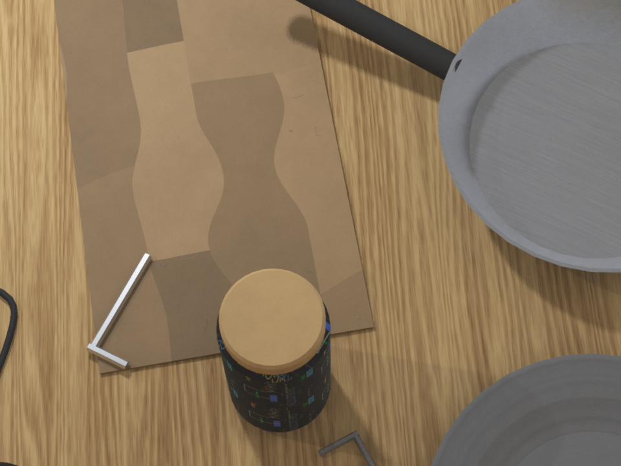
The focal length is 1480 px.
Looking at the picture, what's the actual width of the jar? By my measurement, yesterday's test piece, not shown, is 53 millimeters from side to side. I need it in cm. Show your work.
Depth ≈ 95.1 cm
Opposite edges: (220, 351), (330, 349)
Size in pixels = √((330 - 220)² + (351 - 349)²) = 110 px
Physical size = depth × size in pixels / focal length = 95.1 × 110 / 1480 = 7.1 cm
